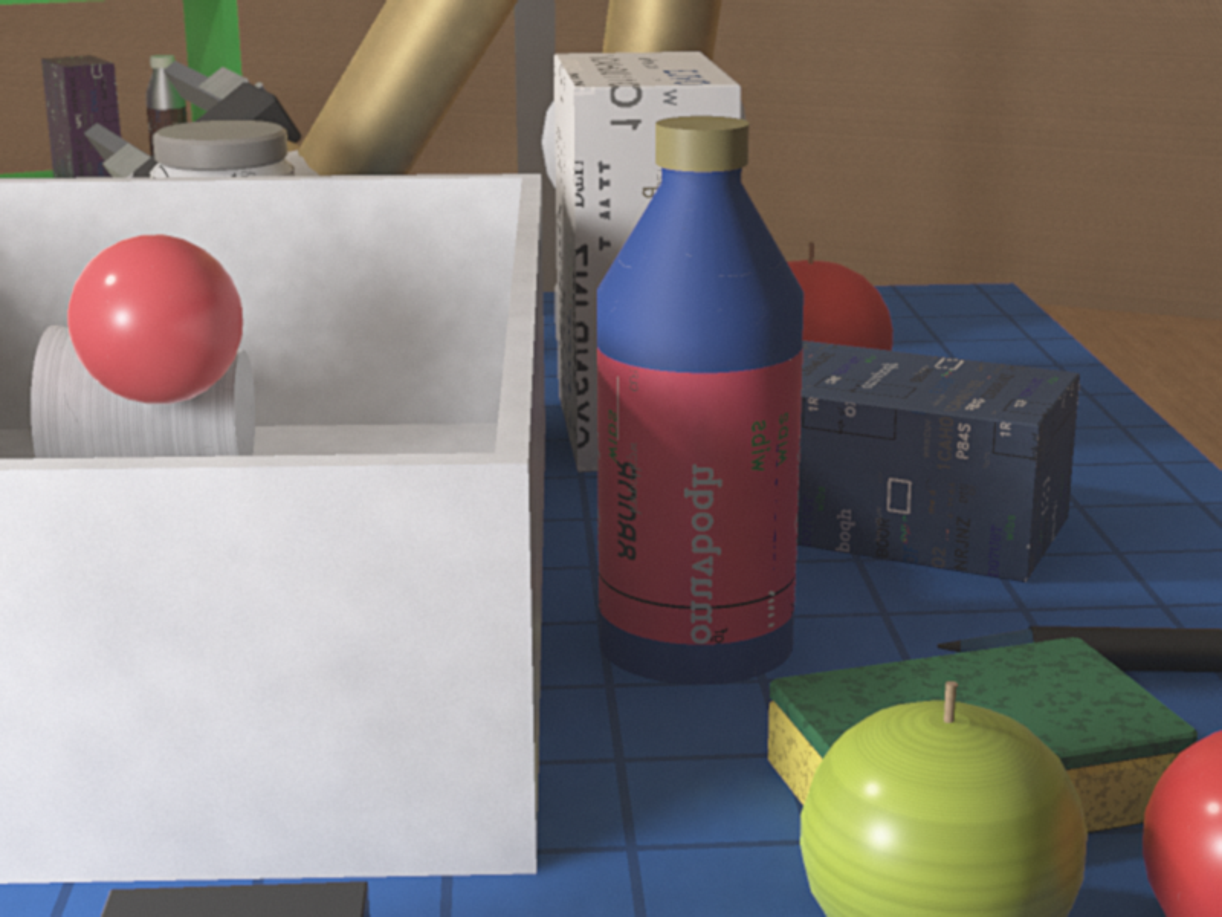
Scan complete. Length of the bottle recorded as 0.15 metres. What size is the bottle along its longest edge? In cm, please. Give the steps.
Real size = 15.0 cm, as given
So the length is 15.0 cm.
